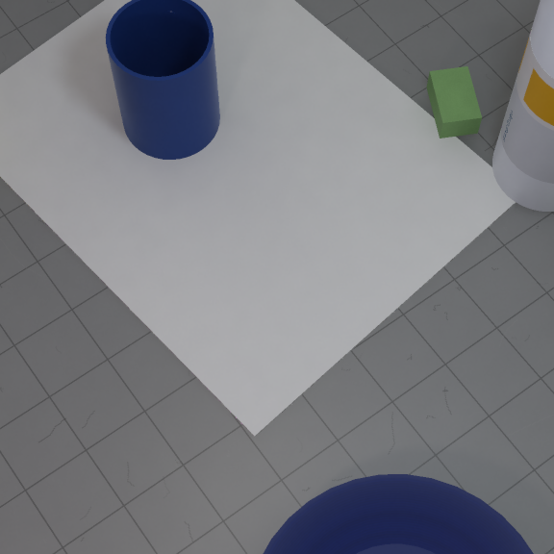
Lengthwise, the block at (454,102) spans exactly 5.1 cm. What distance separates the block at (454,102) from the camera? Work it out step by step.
Actual size = 5.1 cm (from the question)
Edge pixels: (446, 69), (462, 135)
Size in pixels = √((462 − 446)² + (135 − 69)²) = 68 px
Focal length ≈ 1190 px
Depth = focal length × actual size / size in pixels = 1190 × 5.1 / 68 = 89.2 cm
